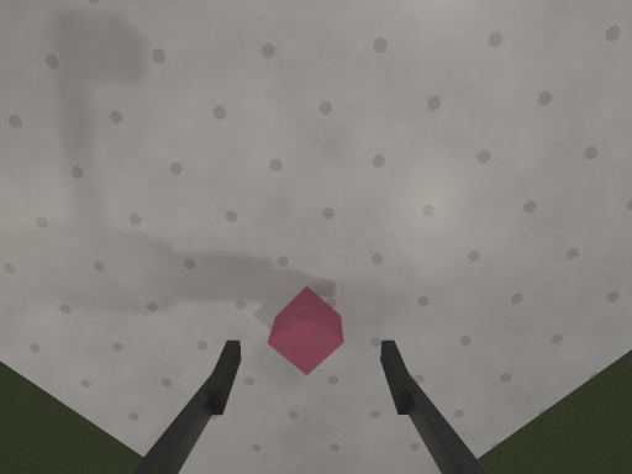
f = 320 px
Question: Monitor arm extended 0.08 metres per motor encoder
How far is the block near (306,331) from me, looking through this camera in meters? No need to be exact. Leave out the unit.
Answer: 0.22

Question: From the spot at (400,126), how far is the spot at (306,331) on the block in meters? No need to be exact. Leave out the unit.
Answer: 0.16

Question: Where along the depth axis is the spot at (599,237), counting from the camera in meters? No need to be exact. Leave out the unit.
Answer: 0.24

